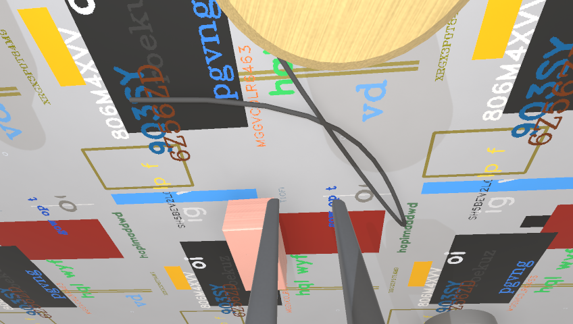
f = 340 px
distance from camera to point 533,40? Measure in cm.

Approx. 20cm

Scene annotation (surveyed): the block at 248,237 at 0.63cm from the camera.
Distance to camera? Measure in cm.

About 27cm, going by the photo. Is 0.63cm a typo?

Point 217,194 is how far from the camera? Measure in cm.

Approx. 29cm

